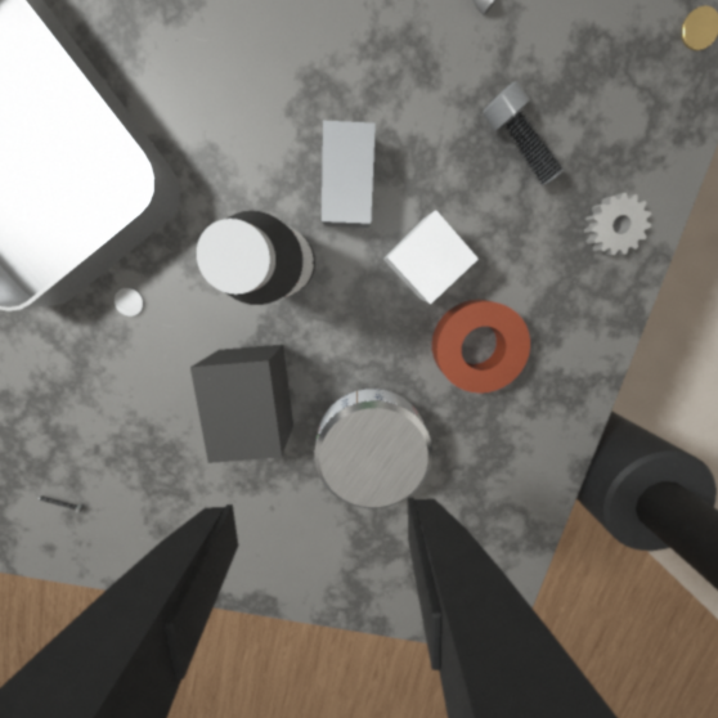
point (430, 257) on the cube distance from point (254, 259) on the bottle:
11.8 cm
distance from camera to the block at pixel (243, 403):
24.1 cm
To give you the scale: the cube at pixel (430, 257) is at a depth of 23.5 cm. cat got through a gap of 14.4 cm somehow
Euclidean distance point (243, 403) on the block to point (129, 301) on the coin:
12 cm
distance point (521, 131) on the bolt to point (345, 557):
34.6 cm
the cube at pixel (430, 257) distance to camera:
23.5 cm
